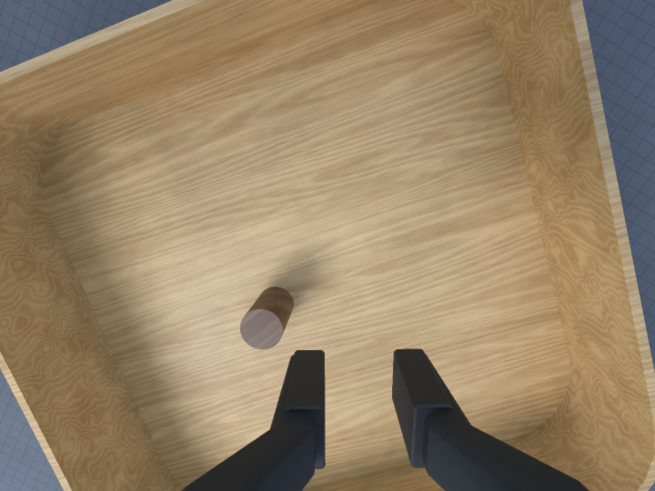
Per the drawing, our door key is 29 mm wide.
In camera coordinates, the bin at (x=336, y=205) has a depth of 218 mm.
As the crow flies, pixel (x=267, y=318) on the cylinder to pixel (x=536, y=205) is 167 mm.
